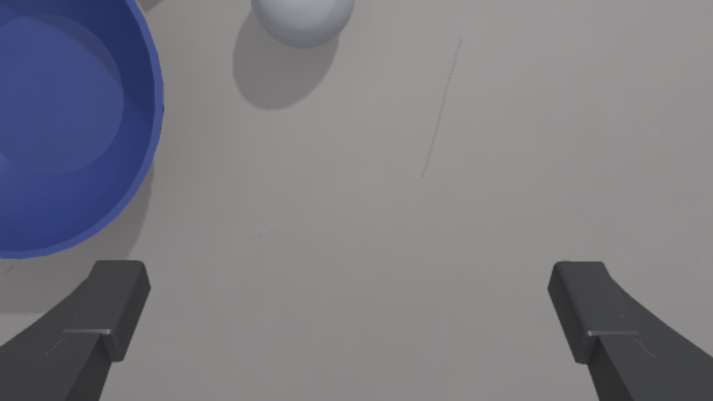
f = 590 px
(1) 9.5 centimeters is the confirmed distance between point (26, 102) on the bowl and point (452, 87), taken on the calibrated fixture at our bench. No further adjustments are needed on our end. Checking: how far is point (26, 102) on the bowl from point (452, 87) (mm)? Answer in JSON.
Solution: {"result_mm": 95}
